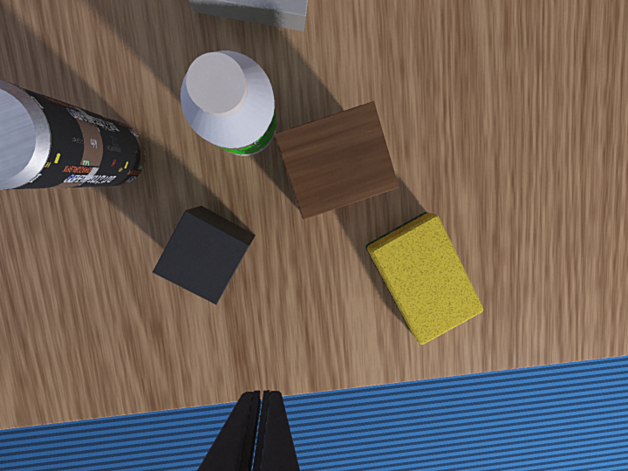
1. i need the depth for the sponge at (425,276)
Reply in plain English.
31.8cm, roughly.
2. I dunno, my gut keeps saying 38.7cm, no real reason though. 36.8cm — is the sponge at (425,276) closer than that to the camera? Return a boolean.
true
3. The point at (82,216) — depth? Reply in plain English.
The point at (82,216) sits about 31.3cm away.
